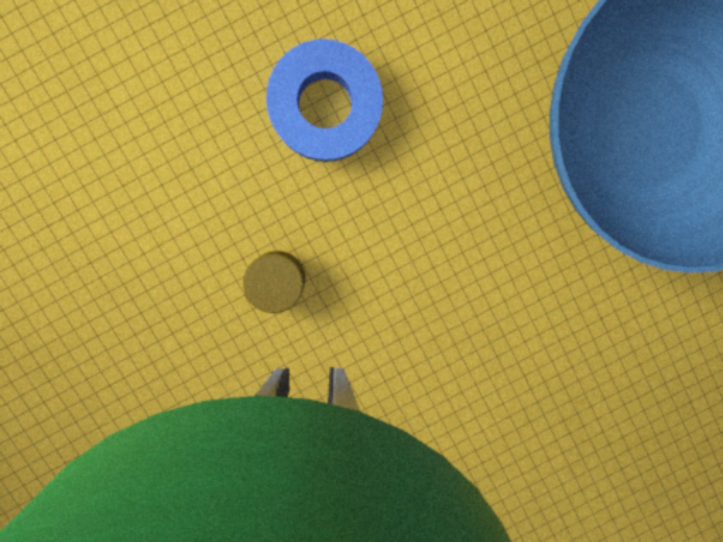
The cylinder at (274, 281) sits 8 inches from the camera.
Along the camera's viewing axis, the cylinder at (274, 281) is 8 inches out.
